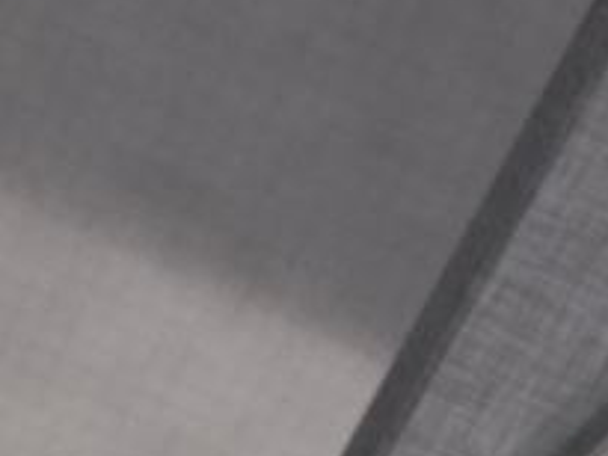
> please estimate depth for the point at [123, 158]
about 0.914 m
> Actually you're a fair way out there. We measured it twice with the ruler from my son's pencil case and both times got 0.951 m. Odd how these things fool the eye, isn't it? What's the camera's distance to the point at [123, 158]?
0.951 m
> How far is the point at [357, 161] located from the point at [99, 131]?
about 0.187 m
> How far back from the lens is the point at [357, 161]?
about 0.951 m
